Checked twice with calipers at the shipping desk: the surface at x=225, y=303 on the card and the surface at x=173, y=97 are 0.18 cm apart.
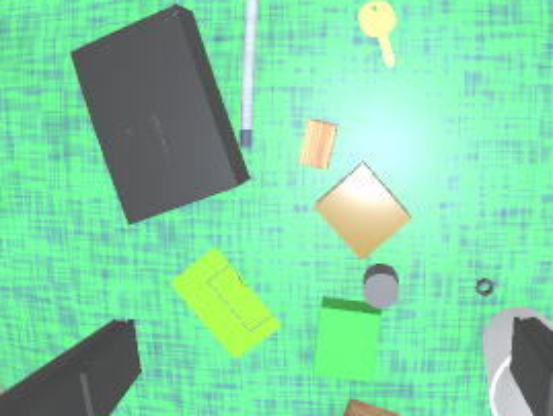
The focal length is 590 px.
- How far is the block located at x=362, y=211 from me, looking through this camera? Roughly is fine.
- around 0.43 meters
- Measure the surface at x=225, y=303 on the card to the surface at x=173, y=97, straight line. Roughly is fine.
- Roughly 0.18 meters. The 0.18 cm figure must have the wrong number or unit.
